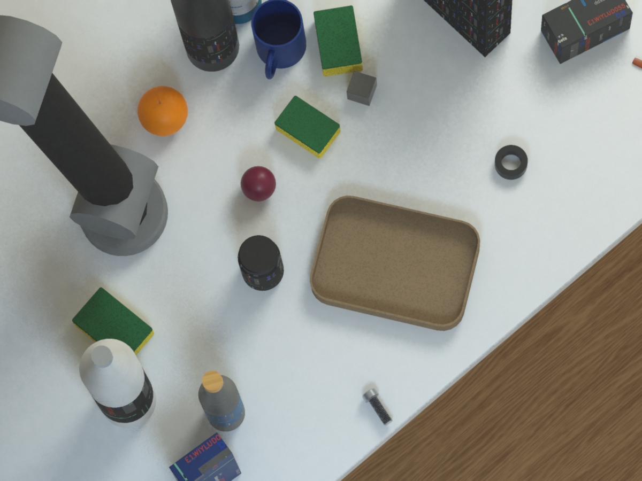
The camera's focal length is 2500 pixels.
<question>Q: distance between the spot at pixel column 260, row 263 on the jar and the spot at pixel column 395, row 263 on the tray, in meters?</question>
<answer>0.23 metres</answer>
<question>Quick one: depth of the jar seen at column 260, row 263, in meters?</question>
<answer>3.88 metres</answer>
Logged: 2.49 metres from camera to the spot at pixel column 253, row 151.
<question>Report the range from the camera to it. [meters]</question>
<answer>2.49 metres</answer>
